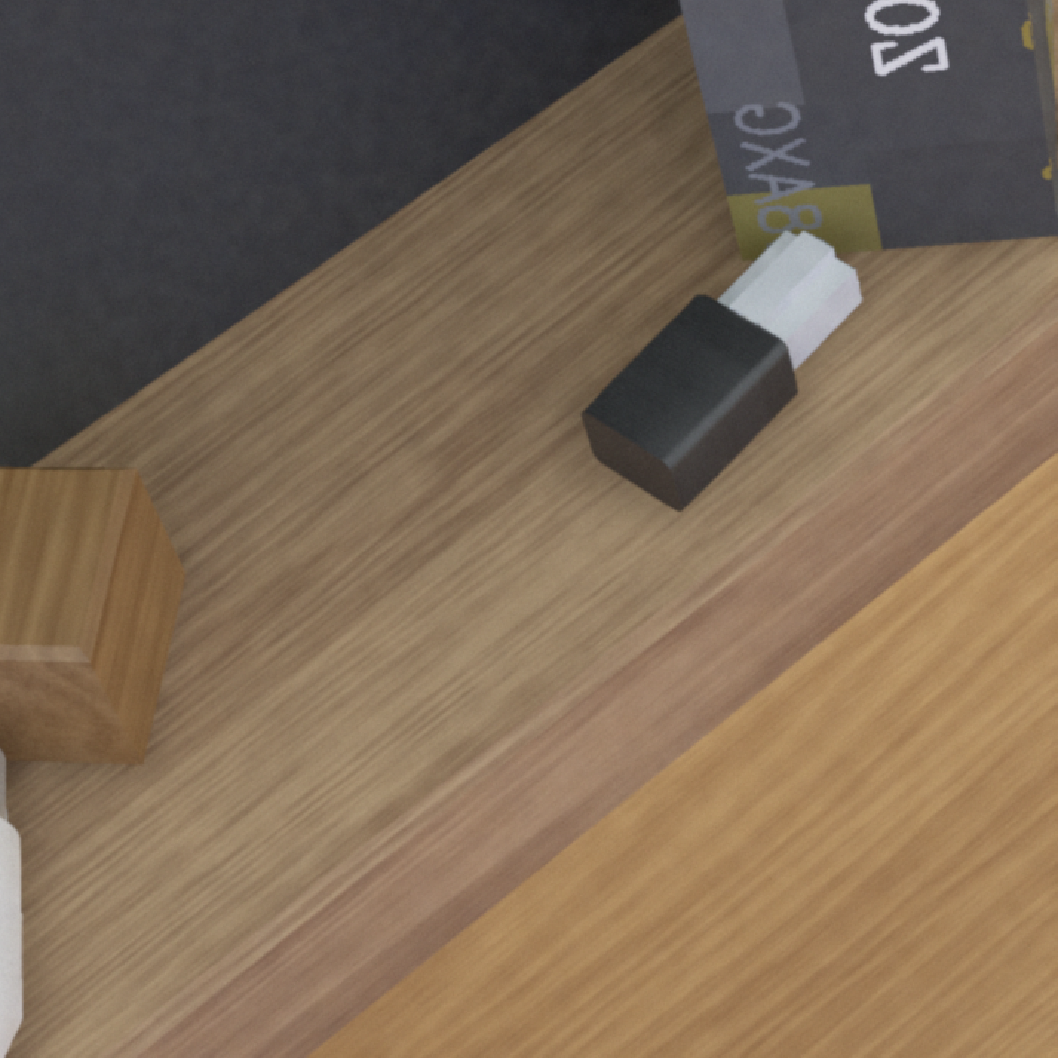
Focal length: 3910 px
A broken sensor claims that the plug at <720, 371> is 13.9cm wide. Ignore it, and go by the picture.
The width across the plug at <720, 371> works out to 1.8cm.
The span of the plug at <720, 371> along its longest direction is 4cm.
